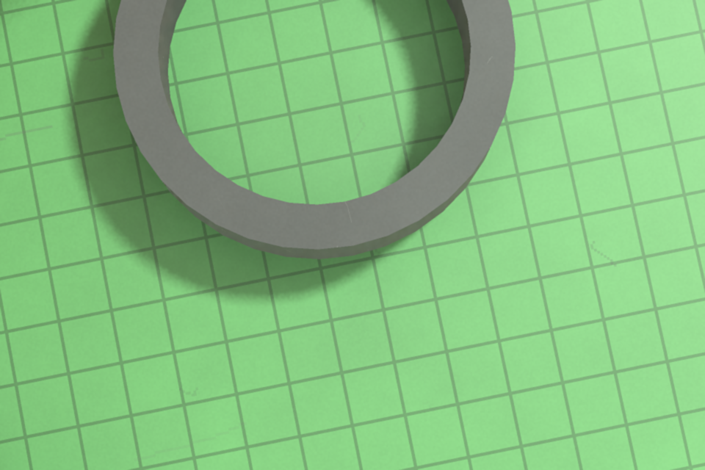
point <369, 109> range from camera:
463 millimetres
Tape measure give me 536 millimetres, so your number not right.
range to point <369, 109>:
536 millimetres
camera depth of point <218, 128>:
535 millimetres
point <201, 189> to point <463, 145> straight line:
74 millimetres
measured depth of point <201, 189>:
505 millimetres
